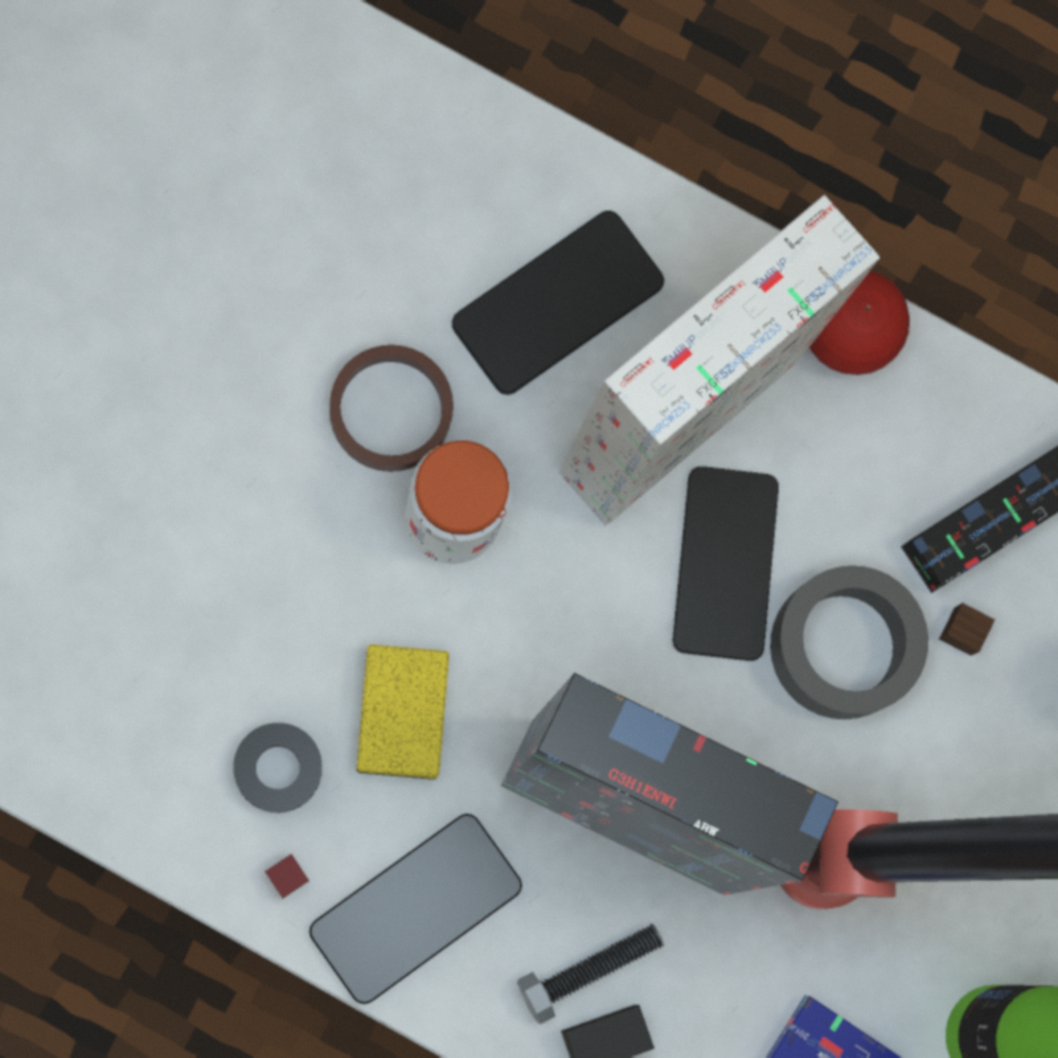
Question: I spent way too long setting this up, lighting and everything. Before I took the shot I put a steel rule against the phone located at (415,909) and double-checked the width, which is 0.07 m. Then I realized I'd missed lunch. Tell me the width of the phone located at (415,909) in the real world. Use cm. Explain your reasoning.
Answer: True span = 7.0 cm, as given
There's nothing to calculate: the width is 7.0 cm.
